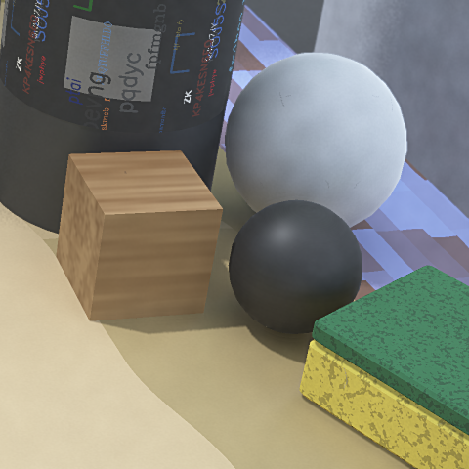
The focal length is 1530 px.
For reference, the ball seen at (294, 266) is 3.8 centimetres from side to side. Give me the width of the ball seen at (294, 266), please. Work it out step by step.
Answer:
True size ≈ 3.8 cm (as stated)
So the width is 3.8 cm.
